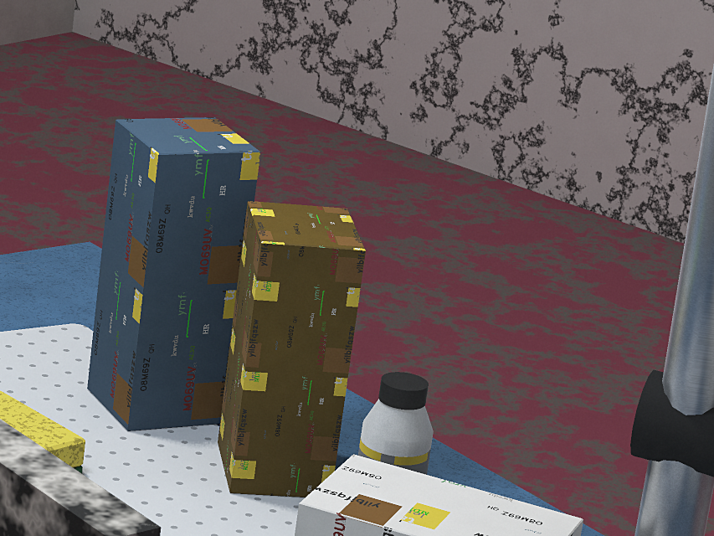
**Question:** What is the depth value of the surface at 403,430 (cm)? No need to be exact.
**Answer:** 169

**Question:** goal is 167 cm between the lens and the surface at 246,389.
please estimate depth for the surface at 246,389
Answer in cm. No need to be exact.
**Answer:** 173

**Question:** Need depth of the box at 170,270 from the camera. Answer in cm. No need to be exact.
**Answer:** 180

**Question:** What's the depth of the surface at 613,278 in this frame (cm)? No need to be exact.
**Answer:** 490

